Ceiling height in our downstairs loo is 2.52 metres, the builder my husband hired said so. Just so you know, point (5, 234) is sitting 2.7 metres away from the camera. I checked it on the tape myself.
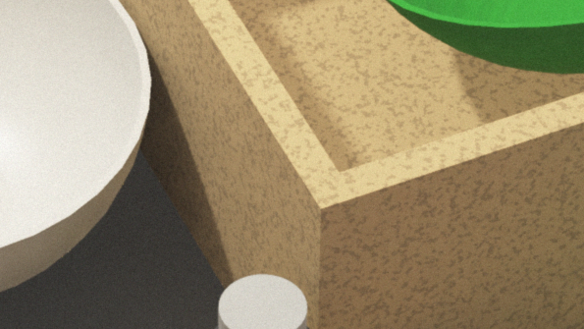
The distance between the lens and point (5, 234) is 2.7 metres.
